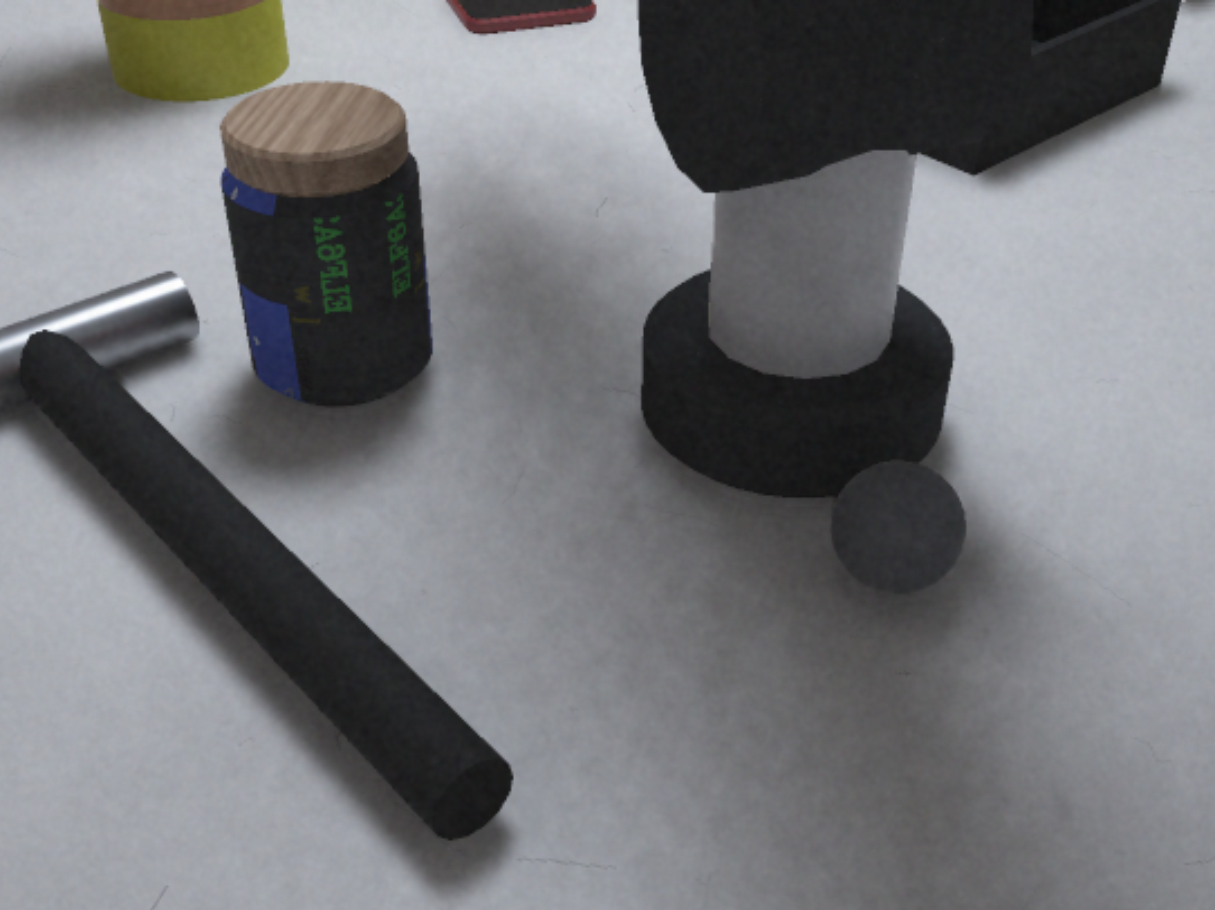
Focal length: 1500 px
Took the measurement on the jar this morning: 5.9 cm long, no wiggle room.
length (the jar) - 5.9 cm.
